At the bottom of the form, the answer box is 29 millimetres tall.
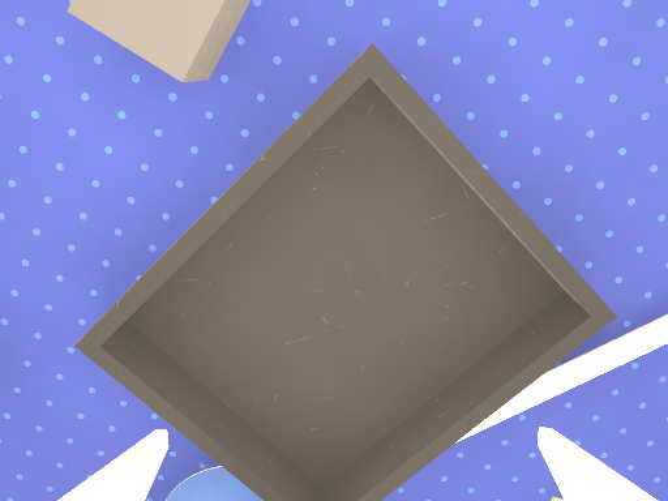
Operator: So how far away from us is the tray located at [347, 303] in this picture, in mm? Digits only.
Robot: 226
